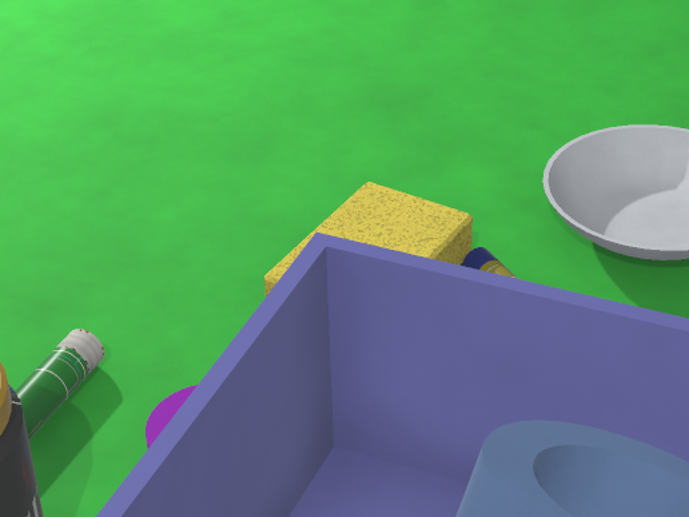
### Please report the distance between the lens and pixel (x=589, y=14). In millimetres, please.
Measured from the camera, pixel (x=589, y=14) is 1124 millimeters away.

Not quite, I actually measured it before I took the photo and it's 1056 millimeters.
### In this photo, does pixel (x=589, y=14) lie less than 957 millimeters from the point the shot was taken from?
No

